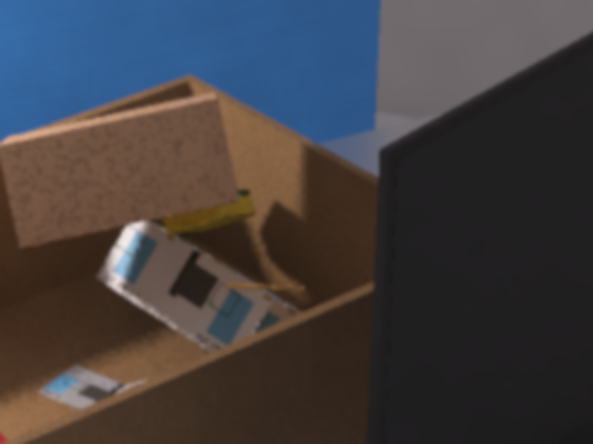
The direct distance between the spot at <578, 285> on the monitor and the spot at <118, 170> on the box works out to 0.41 meters.
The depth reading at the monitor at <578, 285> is 1.97 meters.
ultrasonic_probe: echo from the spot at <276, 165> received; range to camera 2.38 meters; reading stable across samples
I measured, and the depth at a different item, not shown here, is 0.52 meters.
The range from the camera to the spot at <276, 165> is 2.38 meters.
